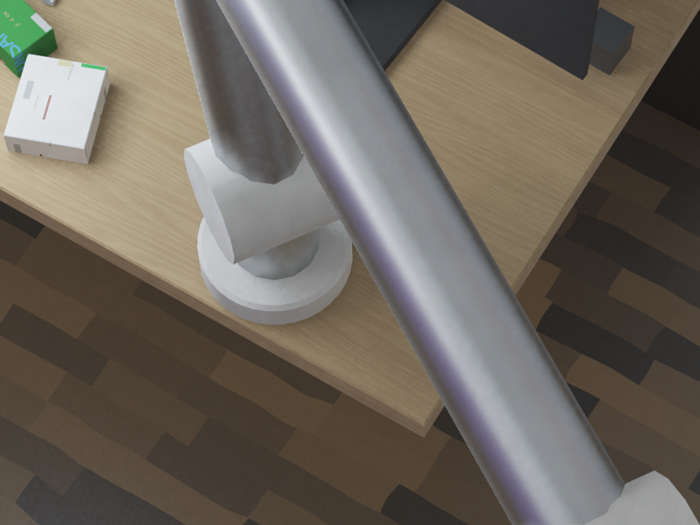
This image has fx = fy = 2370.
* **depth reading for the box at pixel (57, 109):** 2.13 m
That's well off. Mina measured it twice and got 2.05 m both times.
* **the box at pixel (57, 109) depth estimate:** 2.05 m
